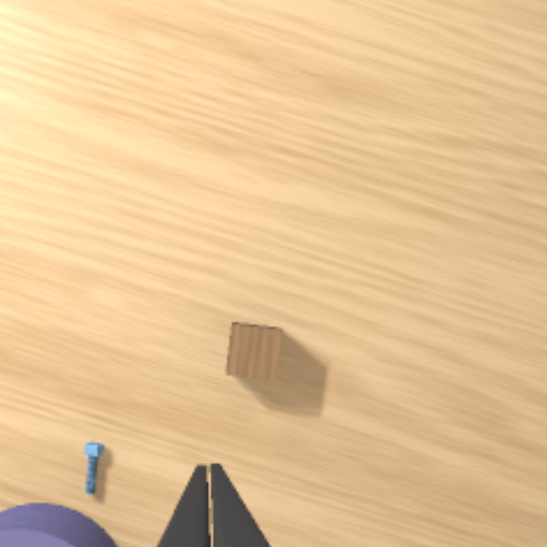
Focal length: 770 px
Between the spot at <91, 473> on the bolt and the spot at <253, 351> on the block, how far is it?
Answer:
It's about 4.5 inches.
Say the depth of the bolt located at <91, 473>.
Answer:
Depth: 16.3 inches.
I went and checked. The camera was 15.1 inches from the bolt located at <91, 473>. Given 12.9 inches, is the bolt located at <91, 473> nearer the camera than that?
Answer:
No
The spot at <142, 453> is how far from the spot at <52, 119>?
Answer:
7 inches
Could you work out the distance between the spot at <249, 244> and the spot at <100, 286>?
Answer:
It comes to 3.1 inches.
